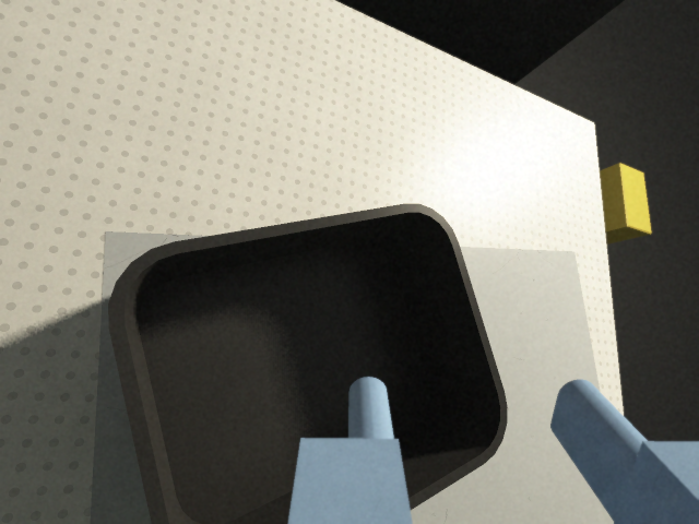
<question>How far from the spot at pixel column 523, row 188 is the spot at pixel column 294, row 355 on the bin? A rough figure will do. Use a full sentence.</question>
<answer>The distance from the spot at pixel column 294, row 355 on the bin to the spot at pixel column 523, row 188 is 32 cm.</answer>
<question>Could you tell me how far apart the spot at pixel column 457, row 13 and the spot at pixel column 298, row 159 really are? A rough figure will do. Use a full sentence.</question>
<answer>In the real scene, the spot at pixel column 457, row 13 and the spot at pixel column 298, row 159 are separated by 42 cm, point to point.</answer>
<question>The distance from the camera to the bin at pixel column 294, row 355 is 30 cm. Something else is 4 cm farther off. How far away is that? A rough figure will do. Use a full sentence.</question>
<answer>Going by the figure you gave, it's 34 cm.</answer>
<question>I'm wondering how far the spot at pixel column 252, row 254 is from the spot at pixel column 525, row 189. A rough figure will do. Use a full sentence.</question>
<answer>Taking depth into account, the spot at pixel column 525, row 189 and the spot at pixel column 252, row 254 are 36 cm apart.</answer>
